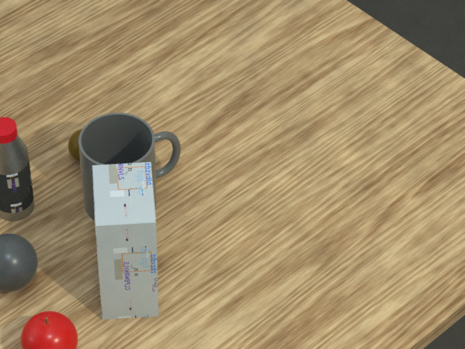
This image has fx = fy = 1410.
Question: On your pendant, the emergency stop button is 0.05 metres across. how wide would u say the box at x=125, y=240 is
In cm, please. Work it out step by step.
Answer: Depth ≈ 149.7 cm
Edges: (96, 242), (156, 239)
Apparent size = √((156 - 96)² + (242 - 239)²) = 60 px
Physical size = depth × apparent size / focal length = 149.7 × 60 / 1410 = 6.4 cm
